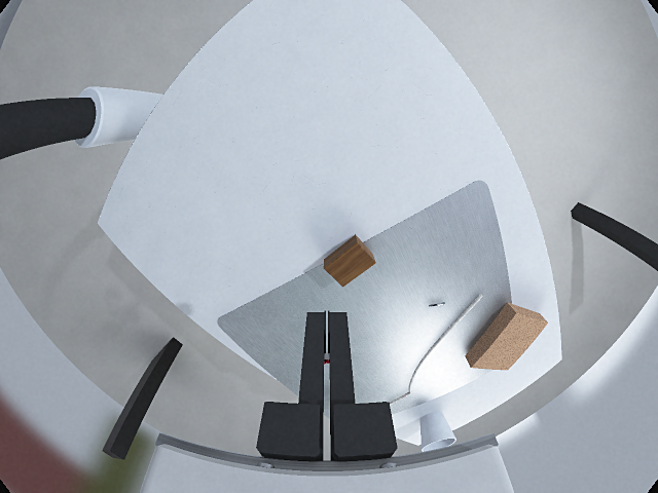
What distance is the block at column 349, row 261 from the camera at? 10.9 inches.
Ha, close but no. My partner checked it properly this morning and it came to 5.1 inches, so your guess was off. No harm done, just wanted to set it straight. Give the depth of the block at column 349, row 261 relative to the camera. 5.1 inches.
